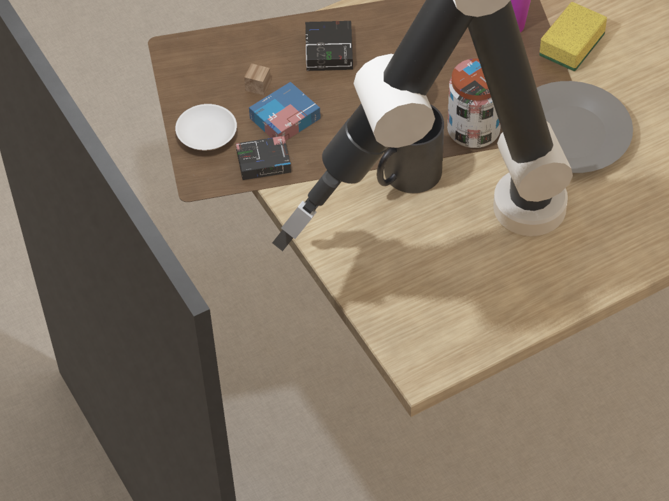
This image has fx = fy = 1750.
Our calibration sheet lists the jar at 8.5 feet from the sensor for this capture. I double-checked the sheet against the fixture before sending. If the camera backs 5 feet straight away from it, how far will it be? 13.5 feet
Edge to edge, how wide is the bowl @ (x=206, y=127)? 0.3 feet
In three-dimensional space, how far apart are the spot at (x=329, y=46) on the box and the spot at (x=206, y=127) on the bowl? 0.8 feet
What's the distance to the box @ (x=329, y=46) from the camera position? 9.1 feet
